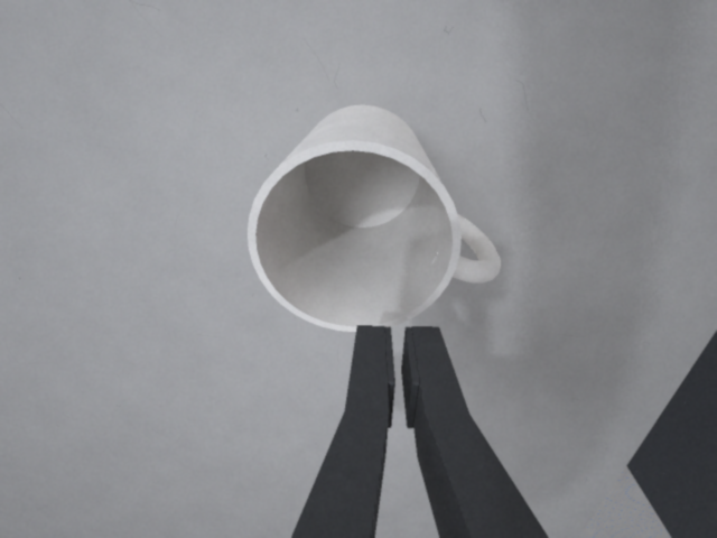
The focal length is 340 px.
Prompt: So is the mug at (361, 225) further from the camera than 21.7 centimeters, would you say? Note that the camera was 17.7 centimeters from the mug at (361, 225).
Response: no

